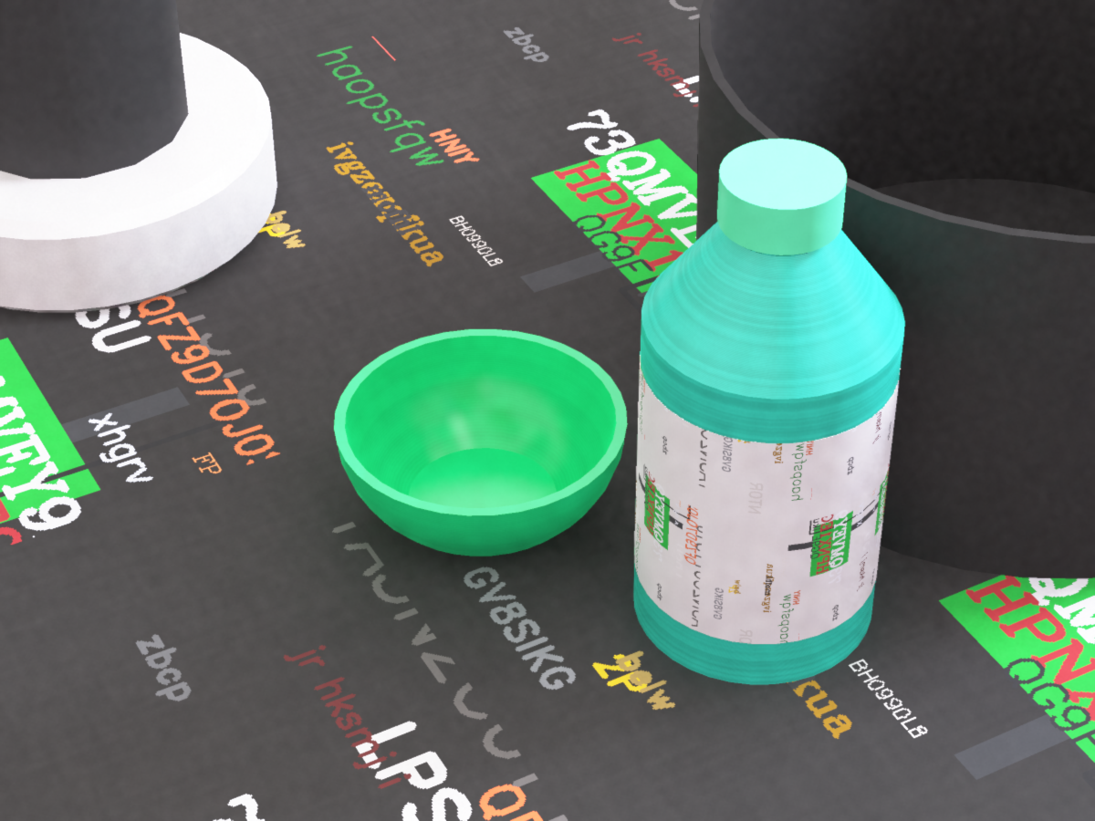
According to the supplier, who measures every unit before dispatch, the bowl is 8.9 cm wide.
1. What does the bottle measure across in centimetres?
~7.2 cm
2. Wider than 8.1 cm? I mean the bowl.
yes
